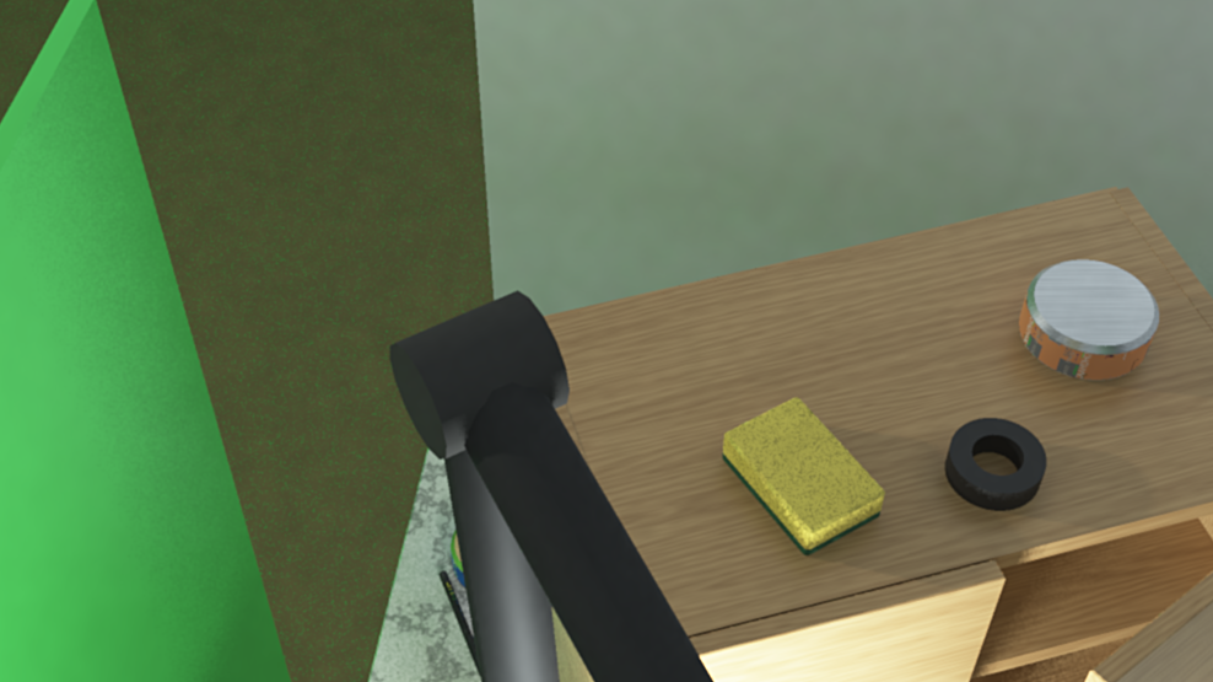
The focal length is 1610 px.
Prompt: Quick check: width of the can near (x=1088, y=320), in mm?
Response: Around 82 mm

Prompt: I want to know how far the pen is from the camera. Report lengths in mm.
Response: Around 1483 mm

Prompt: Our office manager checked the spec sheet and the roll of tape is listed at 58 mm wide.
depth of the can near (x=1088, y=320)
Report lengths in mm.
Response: Around 1065 mm

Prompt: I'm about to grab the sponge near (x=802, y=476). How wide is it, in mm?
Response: Around 65 mm

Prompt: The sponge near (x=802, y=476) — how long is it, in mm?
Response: Around 94 mm

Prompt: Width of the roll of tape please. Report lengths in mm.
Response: 58 mm

